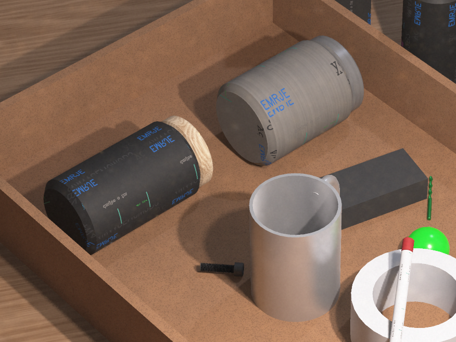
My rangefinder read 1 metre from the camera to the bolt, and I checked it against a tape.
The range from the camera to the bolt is 1 metre.
